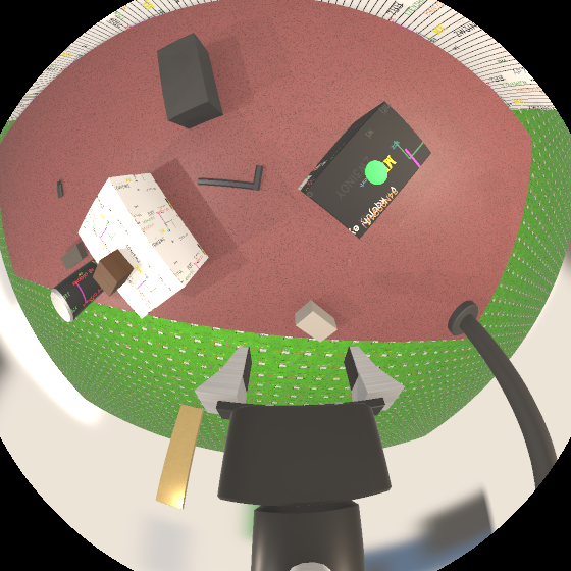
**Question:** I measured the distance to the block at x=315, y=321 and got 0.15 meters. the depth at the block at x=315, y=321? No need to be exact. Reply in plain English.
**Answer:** The block at x=315, y=321 has a depth from the camera of 0.15 meters.

